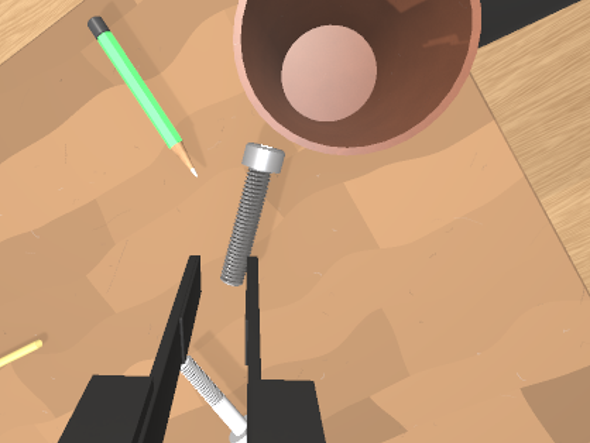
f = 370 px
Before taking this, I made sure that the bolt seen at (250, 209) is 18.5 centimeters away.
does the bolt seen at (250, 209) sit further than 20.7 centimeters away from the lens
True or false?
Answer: false
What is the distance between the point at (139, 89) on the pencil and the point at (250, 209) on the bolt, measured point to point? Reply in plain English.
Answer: 8.4 centimeters
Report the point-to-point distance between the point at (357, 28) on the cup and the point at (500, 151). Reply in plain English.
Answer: I get 9.1 centimeters.
